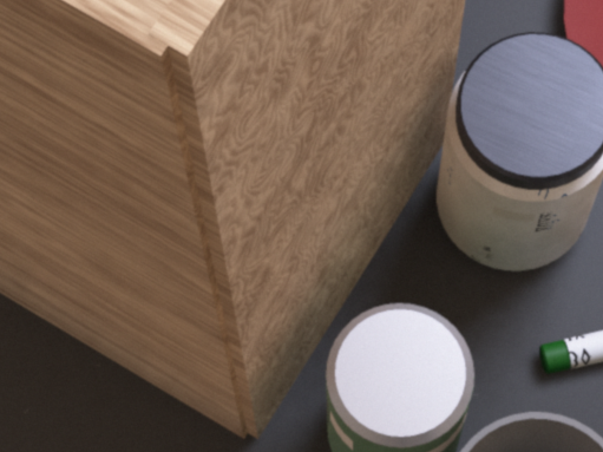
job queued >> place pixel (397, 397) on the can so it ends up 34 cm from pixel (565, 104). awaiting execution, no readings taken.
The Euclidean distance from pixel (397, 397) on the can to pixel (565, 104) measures 15.3 cm.
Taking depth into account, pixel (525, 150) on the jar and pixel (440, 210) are 12.6 cm apart.
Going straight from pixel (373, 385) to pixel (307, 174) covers 15.7 cm.
